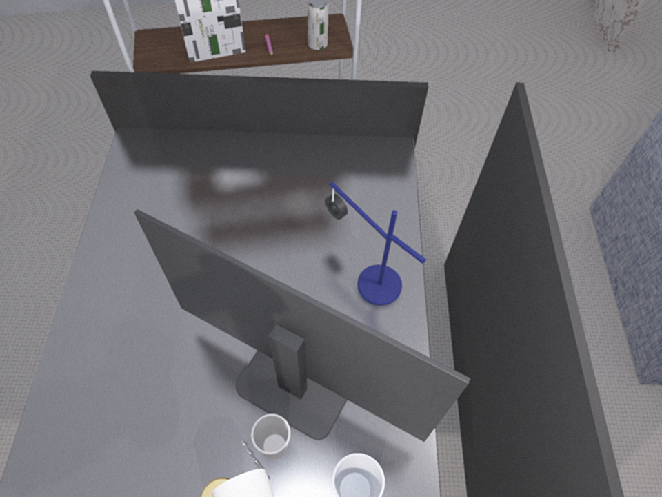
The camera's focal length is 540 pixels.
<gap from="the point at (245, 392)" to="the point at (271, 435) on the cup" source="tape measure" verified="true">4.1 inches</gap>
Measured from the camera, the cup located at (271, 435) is 42.2 inches away.
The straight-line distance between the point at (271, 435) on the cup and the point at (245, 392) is 4.1 inches.
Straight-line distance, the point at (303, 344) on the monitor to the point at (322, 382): 6.6 inches.
